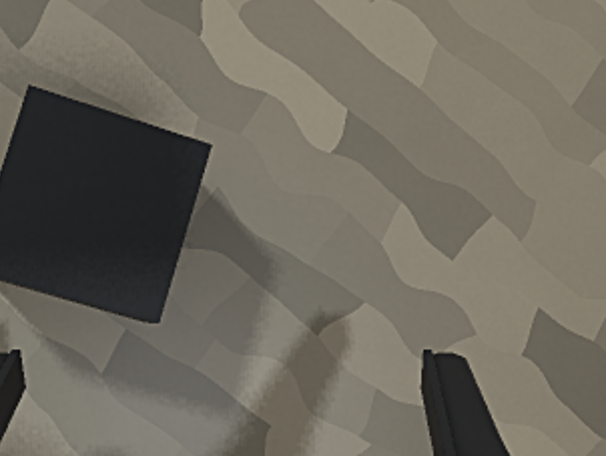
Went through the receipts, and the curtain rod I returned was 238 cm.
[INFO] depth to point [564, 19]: 17 cm
